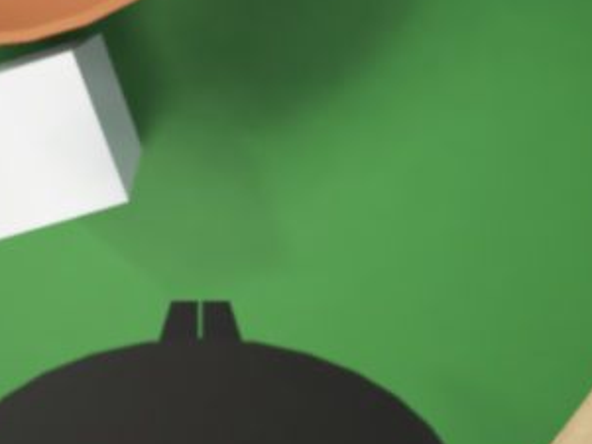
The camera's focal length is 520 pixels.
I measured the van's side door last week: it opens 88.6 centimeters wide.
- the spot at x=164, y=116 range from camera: 18.6 centimeters.
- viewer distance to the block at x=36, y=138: 13.6 centimeters.
